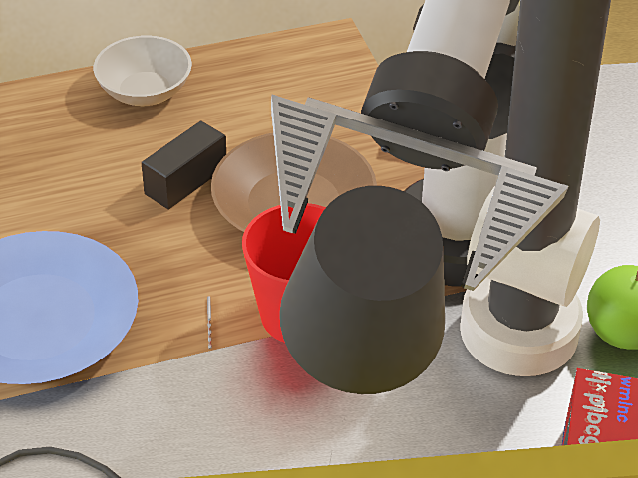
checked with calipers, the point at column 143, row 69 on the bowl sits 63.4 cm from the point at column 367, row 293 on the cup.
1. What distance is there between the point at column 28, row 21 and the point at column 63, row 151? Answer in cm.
About 38.6 cm
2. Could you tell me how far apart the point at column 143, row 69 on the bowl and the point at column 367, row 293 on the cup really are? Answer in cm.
63.4 cm
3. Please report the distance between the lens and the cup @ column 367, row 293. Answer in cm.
About 54.7 cm
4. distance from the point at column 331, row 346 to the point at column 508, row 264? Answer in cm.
About 31.4 cm
